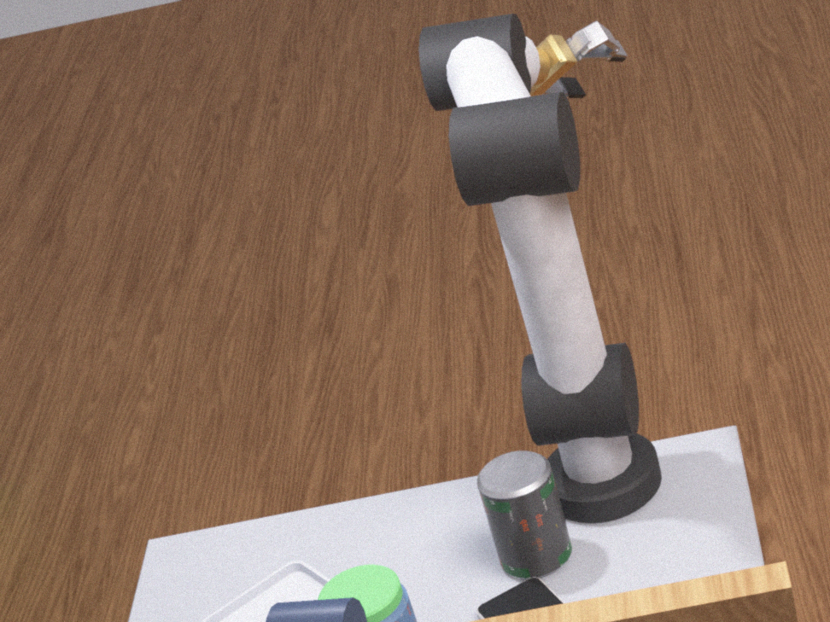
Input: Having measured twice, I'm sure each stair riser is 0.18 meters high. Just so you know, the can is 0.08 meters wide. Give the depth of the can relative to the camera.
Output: About 1.97 meters
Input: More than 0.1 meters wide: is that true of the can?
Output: No
